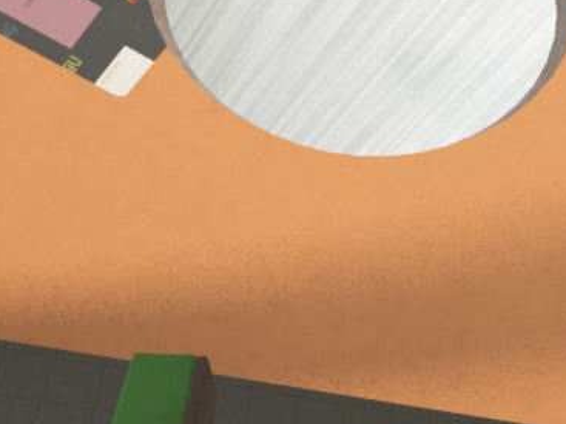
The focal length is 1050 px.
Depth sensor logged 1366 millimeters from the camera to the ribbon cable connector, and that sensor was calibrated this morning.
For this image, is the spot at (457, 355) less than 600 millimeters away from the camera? yes
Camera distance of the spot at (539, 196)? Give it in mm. 367 millimeters
